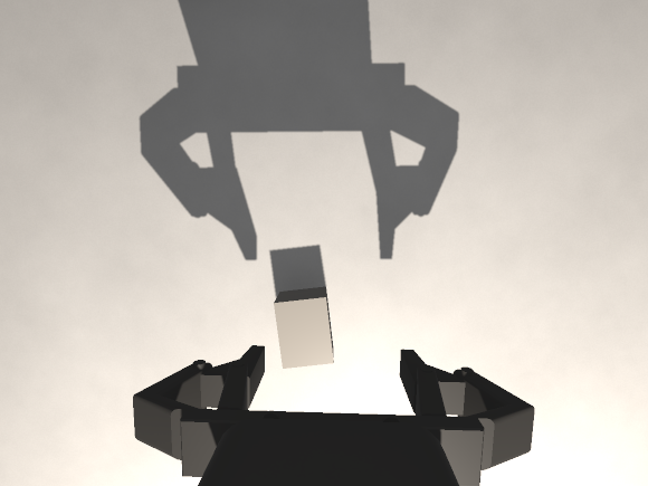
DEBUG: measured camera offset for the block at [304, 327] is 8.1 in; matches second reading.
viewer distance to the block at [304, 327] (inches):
8.1
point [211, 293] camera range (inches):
9.1
